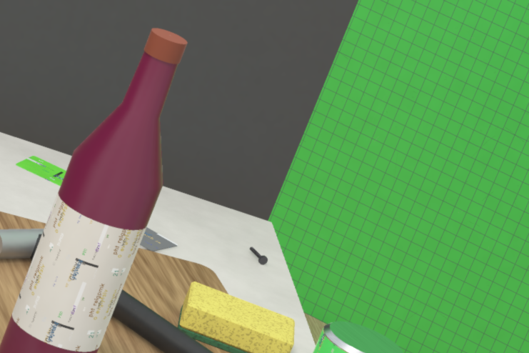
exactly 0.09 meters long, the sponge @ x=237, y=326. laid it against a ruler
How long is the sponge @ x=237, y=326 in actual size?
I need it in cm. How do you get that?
True size ≈ 9.0 cm (given)
There's nothing to calculate: the length is 9.0 cm.
